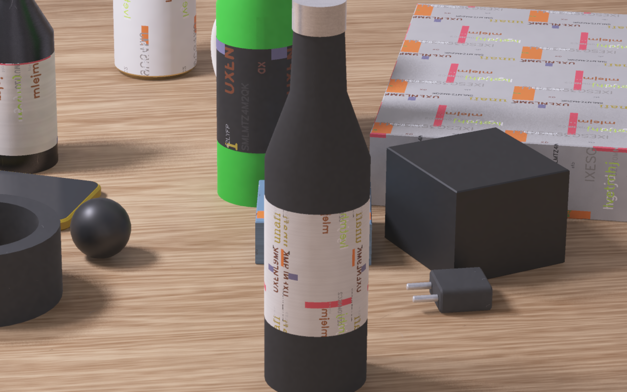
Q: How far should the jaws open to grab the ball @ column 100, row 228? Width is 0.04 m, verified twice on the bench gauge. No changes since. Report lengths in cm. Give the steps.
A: True size ≈ 4.0 cm (your figure)
So the width is 4.0 cm.
